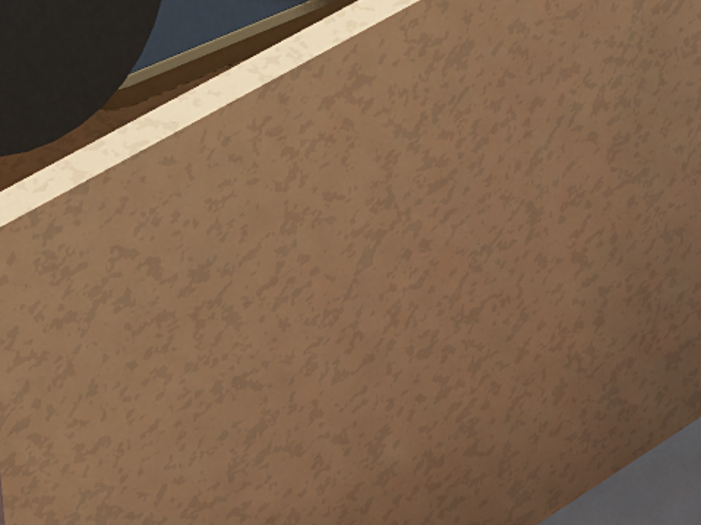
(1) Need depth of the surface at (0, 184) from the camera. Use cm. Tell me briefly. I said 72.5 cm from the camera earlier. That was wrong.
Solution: Around 80.6 cm.
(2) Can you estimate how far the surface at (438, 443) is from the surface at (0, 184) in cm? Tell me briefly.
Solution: Roughly 17.3 cm in a straight line.
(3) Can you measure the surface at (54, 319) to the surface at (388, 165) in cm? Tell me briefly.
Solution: Around 7.9 cm, point to point.
